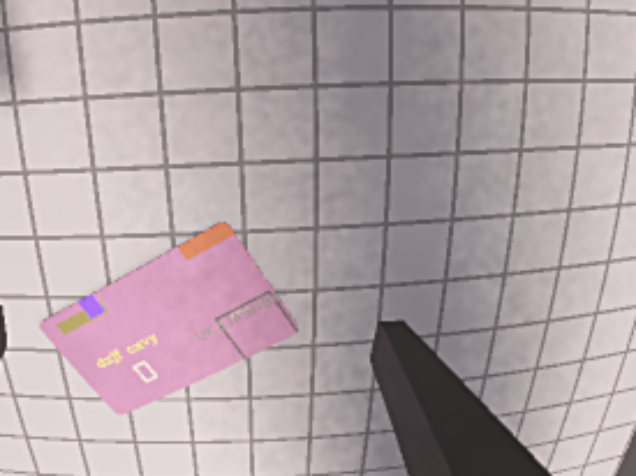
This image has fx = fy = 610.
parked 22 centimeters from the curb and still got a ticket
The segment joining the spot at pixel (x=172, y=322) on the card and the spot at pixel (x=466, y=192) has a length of 11.7 centimeters.
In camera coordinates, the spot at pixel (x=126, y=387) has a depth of 23.1 centimeters.
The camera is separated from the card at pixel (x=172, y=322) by 22 centimeters.
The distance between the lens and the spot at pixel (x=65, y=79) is 17.8 centimeters.
